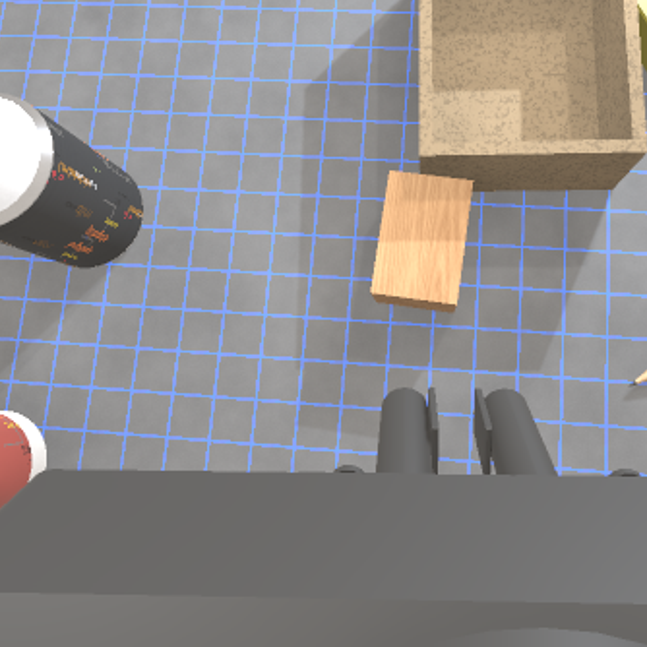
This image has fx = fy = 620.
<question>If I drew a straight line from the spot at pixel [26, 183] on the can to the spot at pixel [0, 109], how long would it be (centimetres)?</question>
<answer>4.3 cm.</answer>
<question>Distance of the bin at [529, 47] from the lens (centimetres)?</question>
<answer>39.3 cm.</answer>
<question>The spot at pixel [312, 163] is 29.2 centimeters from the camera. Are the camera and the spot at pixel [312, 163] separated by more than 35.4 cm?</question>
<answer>No.</answer>
